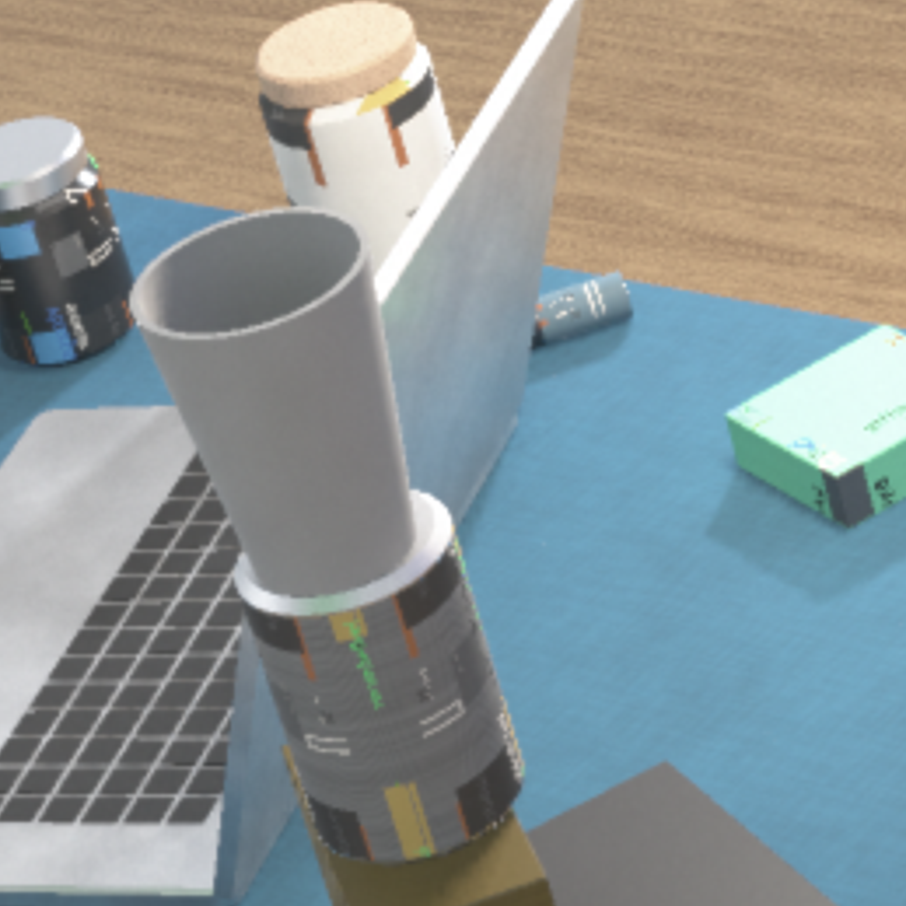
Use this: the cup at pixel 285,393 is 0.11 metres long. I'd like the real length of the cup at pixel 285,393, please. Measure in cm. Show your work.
True size ≈ 11.0 cm (from the question)
Answer: 11.0 cm
